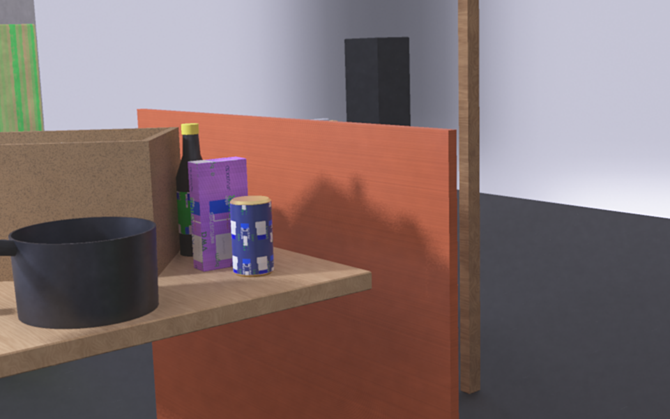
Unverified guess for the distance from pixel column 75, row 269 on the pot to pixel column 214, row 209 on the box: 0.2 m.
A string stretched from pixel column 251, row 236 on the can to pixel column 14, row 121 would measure 2.08 m.
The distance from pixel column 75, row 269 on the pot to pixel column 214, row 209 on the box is 0.35 m.
